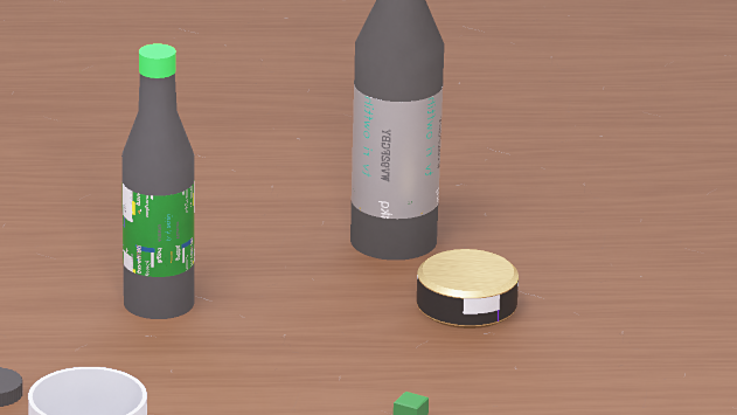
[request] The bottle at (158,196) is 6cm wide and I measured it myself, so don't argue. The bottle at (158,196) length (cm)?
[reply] 24
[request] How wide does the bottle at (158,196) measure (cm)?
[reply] 6
